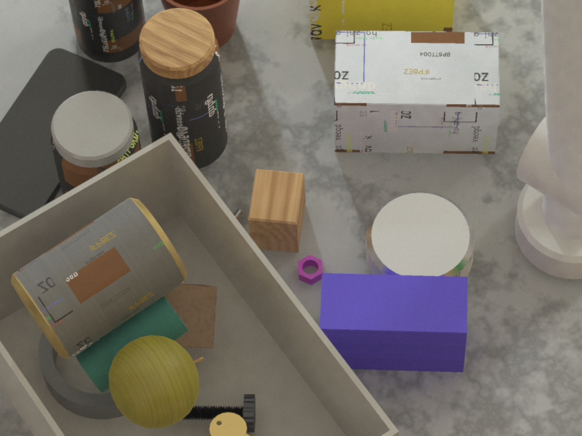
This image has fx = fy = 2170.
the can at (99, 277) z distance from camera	5.1 feet
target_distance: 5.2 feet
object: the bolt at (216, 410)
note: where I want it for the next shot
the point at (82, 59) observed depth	6 feet
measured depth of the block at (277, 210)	5.6 feet
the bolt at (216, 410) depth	5.4 feet
